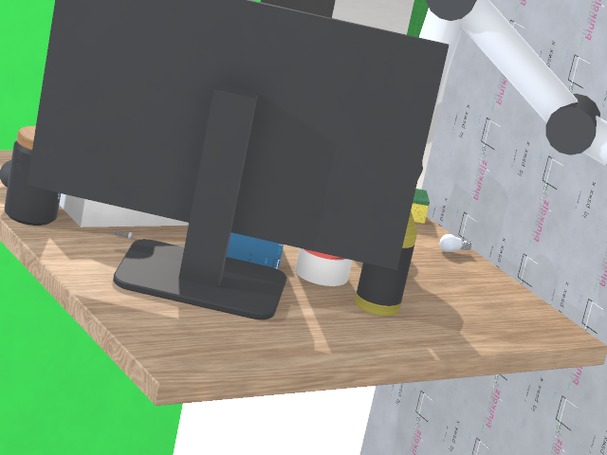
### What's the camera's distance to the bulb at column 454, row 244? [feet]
9.4 feet.

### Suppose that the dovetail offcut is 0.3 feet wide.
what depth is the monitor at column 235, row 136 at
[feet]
8.2 feet.

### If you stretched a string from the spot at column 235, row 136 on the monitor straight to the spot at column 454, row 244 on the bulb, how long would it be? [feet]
1.7 feet.

